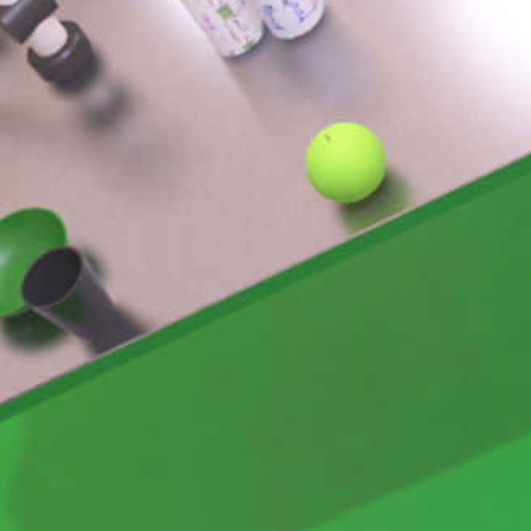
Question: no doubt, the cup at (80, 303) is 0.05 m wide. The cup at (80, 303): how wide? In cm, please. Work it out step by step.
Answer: True size = 5.0 cm (from the question)
So the width is 5.0 cm.
